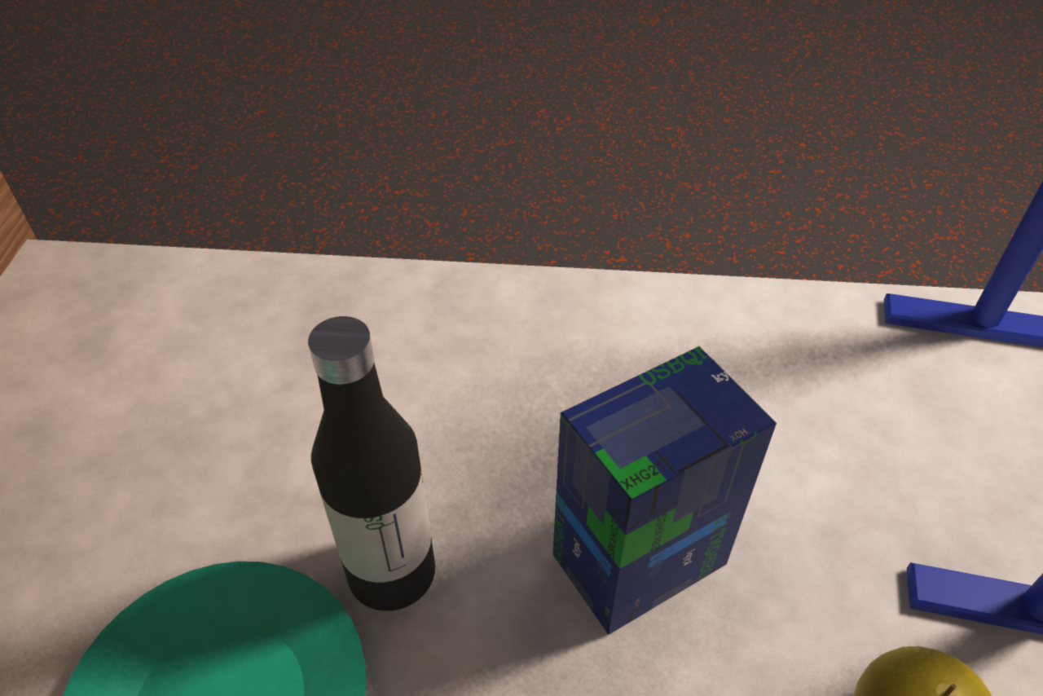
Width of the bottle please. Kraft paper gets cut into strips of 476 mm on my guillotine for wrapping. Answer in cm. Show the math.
Distance from the camera ~ 47.8 cm
Edge pixels: (314, 471), (418, 455)
Apparent size = sqrt((418 - 314)**2 + (471 - 455)**2) = 105 px
Focal length ~ 870 px
Physical size = distance from the camera * apparent size / focal length = 47.8 * 105 / 870 = 5.8 cm
